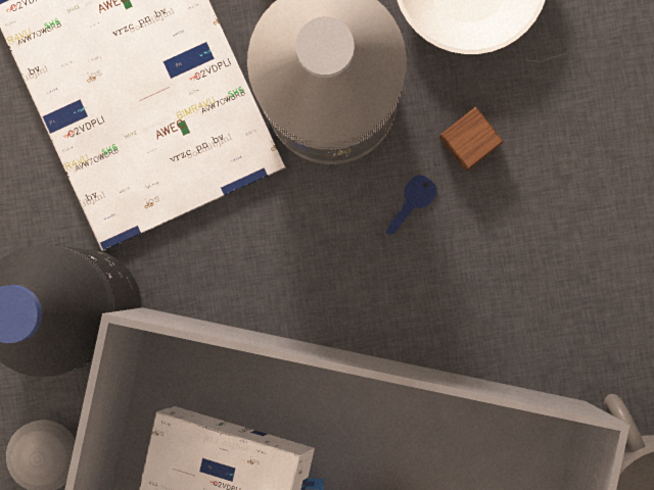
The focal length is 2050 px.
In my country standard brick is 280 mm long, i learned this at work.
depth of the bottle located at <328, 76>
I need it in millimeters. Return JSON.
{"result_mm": 1063}
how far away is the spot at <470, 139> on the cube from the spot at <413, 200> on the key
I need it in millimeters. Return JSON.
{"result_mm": 59}
